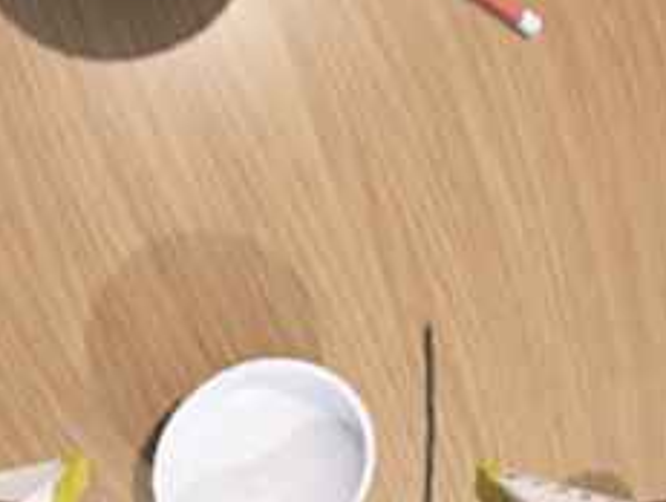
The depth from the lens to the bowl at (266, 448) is 25.4 centimetres.
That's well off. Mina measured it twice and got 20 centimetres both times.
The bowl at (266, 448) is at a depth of 20 centimetres.
